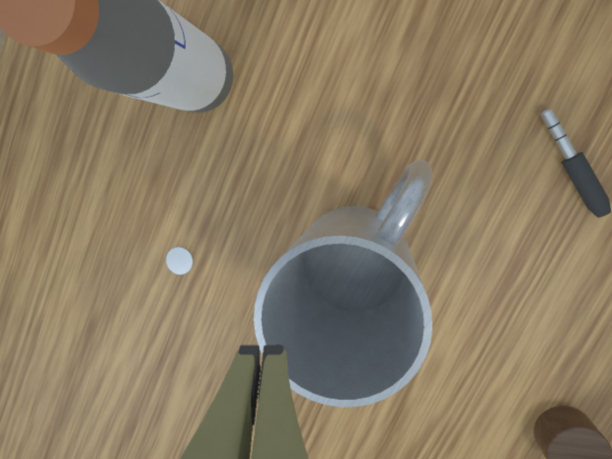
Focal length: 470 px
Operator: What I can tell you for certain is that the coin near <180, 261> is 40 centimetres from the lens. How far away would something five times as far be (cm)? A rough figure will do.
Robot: 200 centimetres
